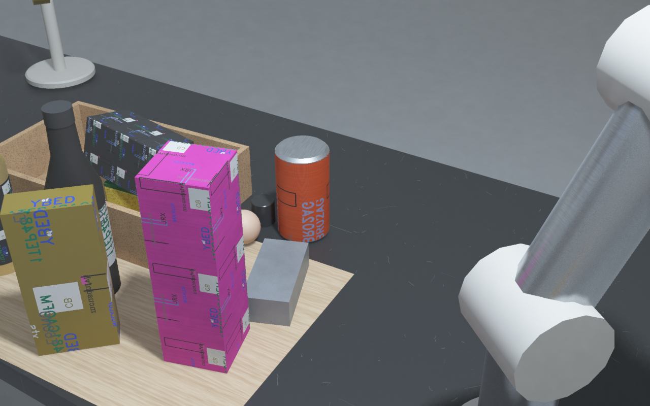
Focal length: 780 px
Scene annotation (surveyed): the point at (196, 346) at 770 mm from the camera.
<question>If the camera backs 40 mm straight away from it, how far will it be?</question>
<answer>810 mm</answer>
